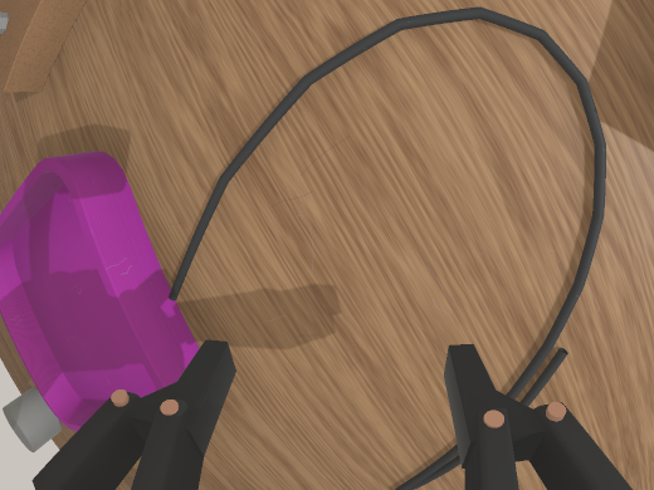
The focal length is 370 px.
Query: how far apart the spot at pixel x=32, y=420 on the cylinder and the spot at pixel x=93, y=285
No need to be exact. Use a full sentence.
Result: A string stretched from the spot at pixel x=32, y=420 on the cylinder to the spot at pixel x=93, y=285 would measure 27 cm.
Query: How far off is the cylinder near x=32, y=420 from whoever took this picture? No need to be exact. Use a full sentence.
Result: The cylinder near x=32, y=420 sits 30 cm from the camera.
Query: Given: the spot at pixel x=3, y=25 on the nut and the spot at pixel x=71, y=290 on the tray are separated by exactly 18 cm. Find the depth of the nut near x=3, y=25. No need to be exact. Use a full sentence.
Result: The distance from the camera to the nut near x=3, y=25 is 14 cm.
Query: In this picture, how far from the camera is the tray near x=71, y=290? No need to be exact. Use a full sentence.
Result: The depth at the tray near x=71, y=290 is 21 cm.
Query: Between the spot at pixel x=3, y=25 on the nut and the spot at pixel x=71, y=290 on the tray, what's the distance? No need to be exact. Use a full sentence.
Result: From the spot at pixel x=3, y=25 on the nut to the spot at pixel x=71, y=290 on the tray it is 18 cm.
